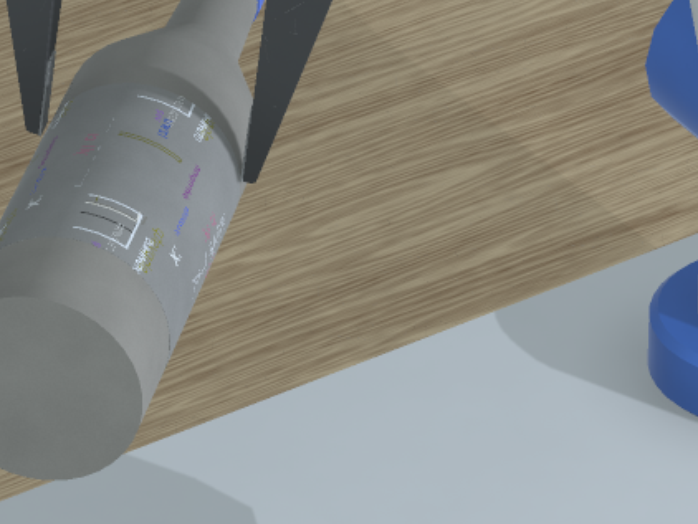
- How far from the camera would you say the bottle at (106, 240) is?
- 1.86 metres.
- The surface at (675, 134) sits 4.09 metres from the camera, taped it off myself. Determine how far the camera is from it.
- 4.09 metres.
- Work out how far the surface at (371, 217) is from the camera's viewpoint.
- 3.99 metres.
